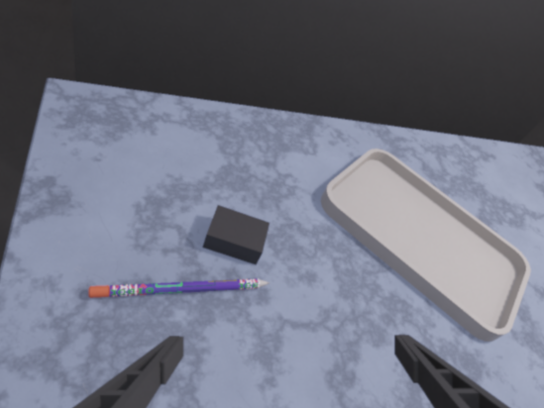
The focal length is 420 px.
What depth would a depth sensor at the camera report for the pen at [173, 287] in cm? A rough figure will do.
32 cm
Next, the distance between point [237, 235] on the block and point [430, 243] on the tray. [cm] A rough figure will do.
22 cm
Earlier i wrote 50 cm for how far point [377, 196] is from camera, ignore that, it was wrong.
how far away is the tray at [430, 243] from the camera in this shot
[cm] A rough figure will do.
45 cm
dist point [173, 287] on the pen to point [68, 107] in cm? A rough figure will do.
23 cm
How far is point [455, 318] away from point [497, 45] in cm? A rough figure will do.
75 cm
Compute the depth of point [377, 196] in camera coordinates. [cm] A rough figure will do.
47 cm
